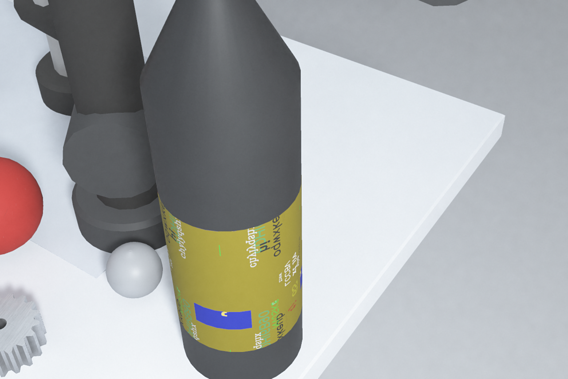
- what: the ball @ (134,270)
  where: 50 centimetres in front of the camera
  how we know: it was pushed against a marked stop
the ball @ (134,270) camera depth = 50 centimetres
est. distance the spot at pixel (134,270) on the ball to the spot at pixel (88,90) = 11 centimetres
